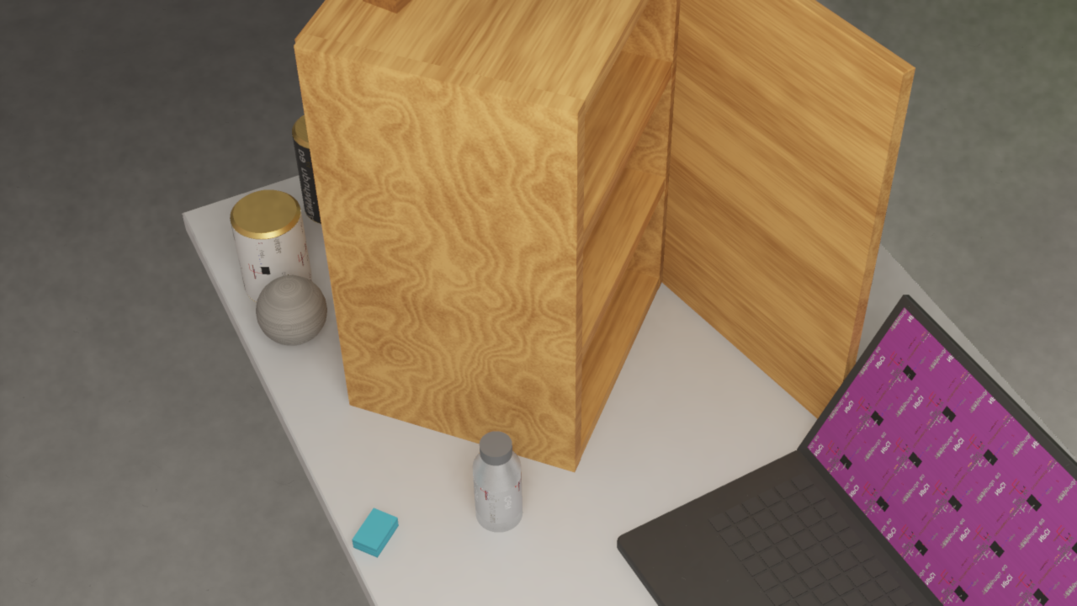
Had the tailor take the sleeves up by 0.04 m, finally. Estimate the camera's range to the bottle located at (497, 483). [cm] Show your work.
Physical size ≈ 4.3 cm
Edges: (474, 482), (521, 480)
Apparent size = √((521 - 474)² + (482 - 480)²) = 47 px
Focal length ≈ 1600 px
Distance = focal length × physical size / apparent size = 1600 × 4.3 / 47 = 146.4 cm
